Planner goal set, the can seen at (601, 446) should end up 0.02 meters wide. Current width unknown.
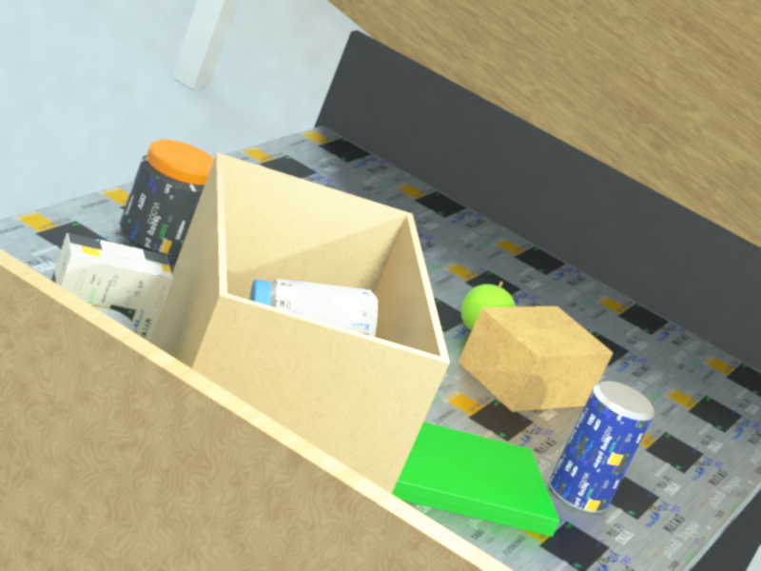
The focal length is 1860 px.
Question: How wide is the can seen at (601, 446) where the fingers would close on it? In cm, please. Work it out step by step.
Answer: Distance: about 186.1 cm
Edge pixels: (572, 432), (630, 461)
Size in pixels = sqrt((630 - 572)^2 + (461 - 432)^2) = 65 px
Physical size = distance * size in pixels / focal length = 186.1 * 65 / 1860 = 6.5 cm
